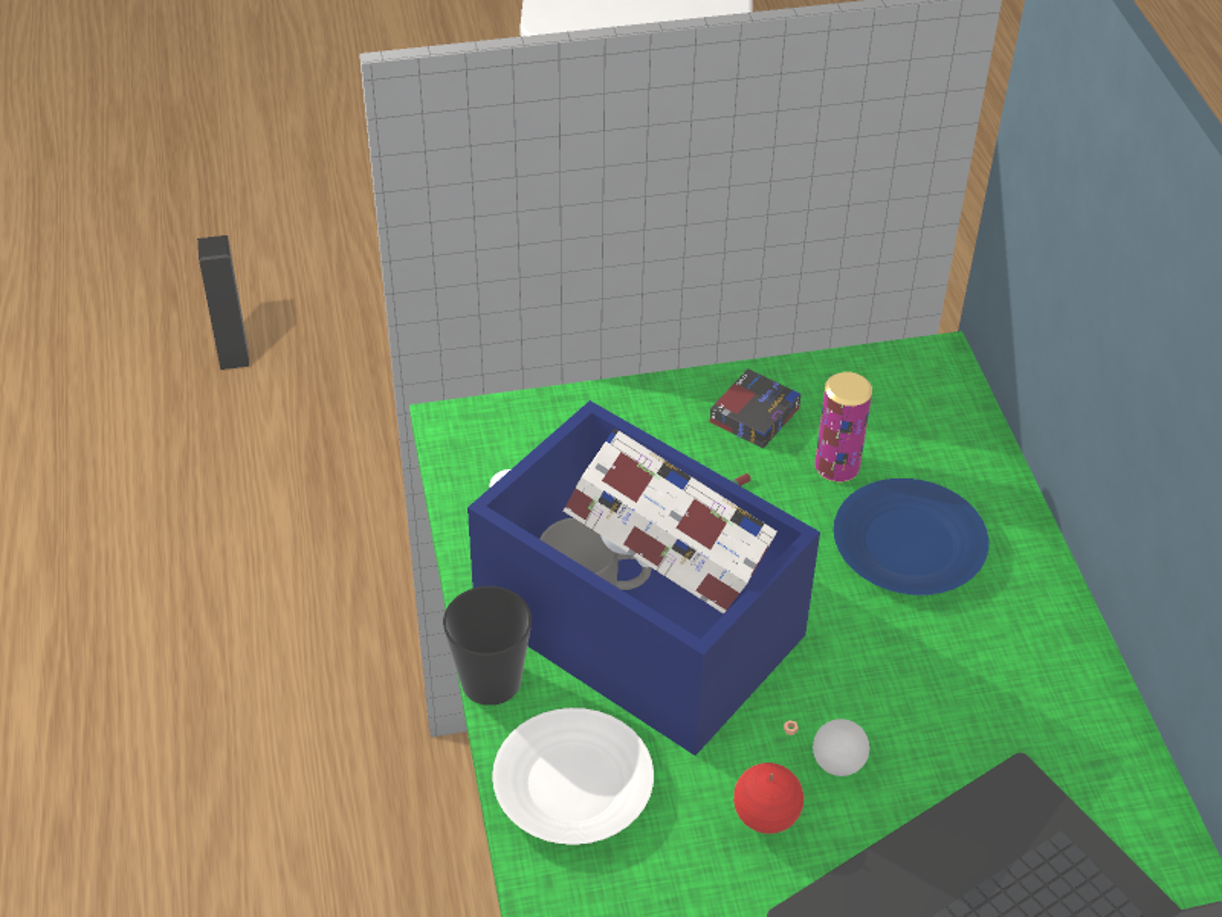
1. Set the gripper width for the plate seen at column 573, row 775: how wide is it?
0.15 m
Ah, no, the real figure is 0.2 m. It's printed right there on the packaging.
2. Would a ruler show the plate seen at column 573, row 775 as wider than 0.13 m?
Yep
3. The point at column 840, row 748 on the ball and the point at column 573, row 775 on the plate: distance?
0.35 m
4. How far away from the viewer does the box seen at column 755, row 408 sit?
2.84 m
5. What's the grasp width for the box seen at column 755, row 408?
0.11 m
